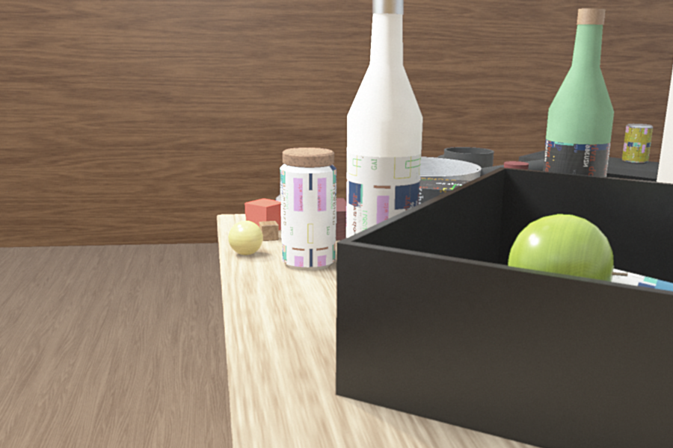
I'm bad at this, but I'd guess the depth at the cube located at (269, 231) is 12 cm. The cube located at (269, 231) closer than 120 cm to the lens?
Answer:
yes
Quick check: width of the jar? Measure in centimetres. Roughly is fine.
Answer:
6 cm
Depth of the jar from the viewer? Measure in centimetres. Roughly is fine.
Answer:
81 cm
